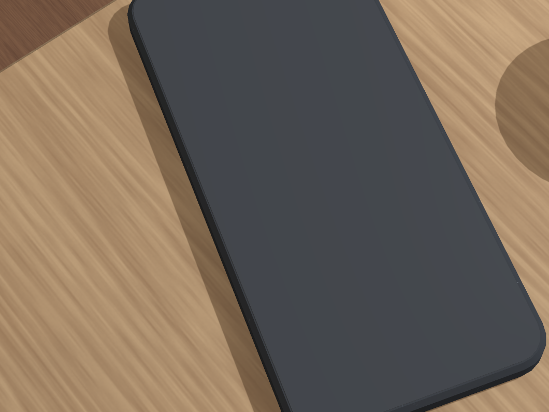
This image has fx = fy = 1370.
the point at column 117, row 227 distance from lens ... 0.4 meters.
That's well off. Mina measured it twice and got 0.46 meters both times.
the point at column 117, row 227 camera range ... 0.46 meters.
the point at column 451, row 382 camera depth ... 0.425 meters.
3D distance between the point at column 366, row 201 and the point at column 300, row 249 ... 0.028 meters.
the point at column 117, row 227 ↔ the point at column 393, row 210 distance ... 0.092 meters.
